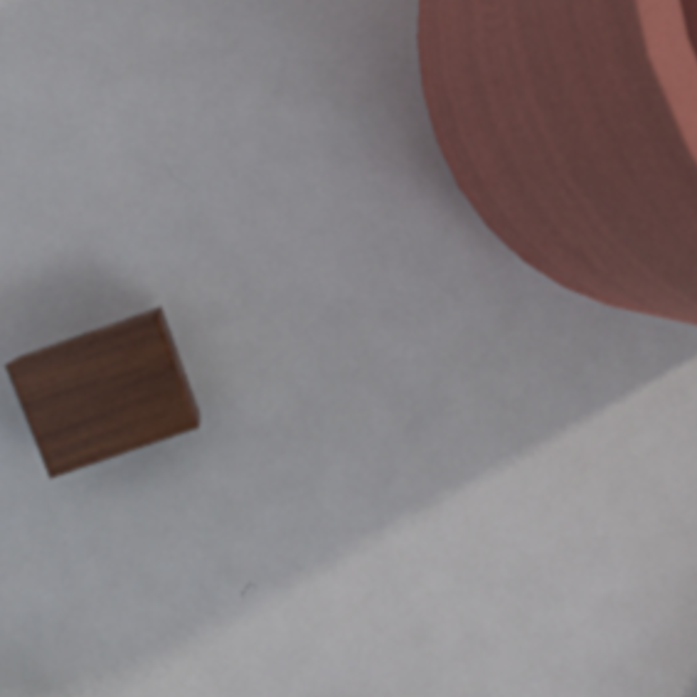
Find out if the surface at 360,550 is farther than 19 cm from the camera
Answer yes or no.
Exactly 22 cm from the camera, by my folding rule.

yes

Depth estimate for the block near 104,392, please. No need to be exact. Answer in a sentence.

The camera is 19 cm from the block near 104,392.

